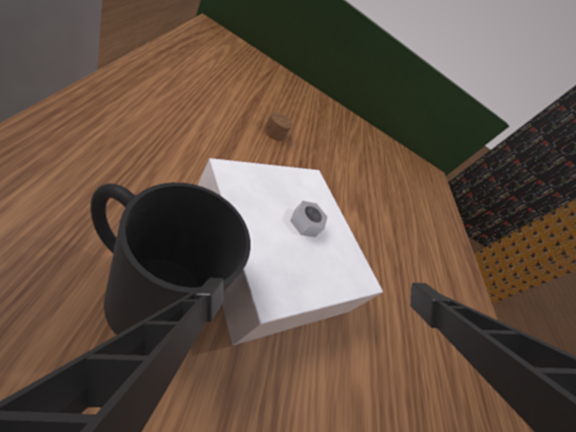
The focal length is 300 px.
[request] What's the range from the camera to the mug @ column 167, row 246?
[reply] 25.6 centimeters
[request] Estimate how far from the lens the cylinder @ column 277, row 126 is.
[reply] 47 centimeters
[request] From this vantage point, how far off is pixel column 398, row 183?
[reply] 62.6 centimeters
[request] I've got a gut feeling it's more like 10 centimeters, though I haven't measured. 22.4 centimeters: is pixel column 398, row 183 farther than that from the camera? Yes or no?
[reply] Yes
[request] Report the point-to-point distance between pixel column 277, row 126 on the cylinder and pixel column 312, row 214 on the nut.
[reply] 21.1 centimeters
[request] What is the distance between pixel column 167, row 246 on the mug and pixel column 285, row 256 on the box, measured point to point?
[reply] 10.4 centimeters
